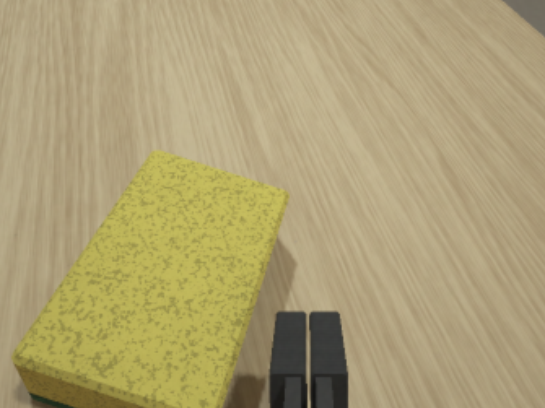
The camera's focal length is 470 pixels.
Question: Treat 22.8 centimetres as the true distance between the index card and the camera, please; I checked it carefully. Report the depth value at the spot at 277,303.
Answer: Around 20.7 centimetres.

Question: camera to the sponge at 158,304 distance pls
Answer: The sponge at 158,304 sits about 16.2 centimetres away.

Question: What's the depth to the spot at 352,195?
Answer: The camera is 25.6 centimetres from the spot at 352,195.

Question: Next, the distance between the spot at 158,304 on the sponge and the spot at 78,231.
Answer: Around 7.3 centimetres, point to point.

